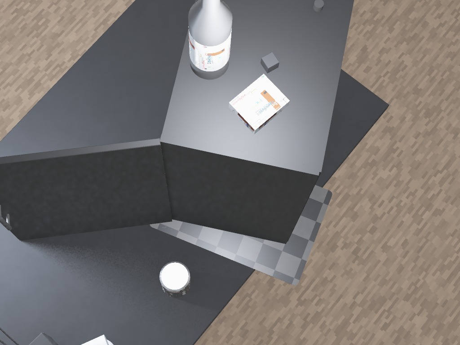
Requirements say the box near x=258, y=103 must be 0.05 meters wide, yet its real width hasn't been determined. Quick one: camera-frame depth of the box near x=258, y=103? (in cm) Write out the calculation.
Actual size ≈ 9.3 cm
Edges: (240, 119), (277, 88)
Apparent size = √((277 − 240)² + (119 − 88)²) = 48 px
Focal length ≈ 840 px
Distance = focal length × actual size ÷ apparent size = 840 × 9.3 ÷ 48 = 162.8 cm
